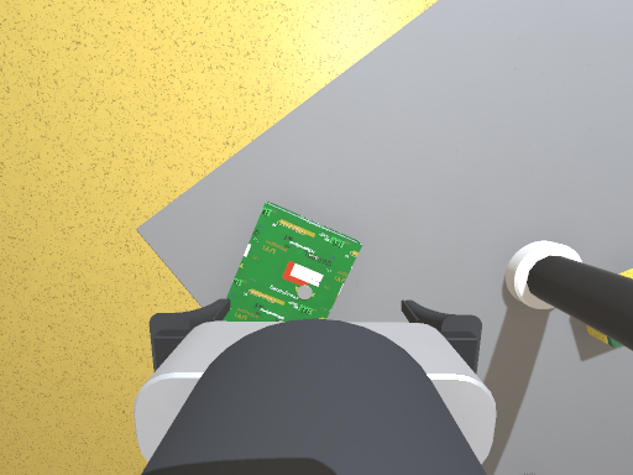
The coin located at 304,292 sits 14.2 in from the camera.
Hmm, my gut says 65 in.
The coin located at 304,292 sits 14.2 in from the camera.
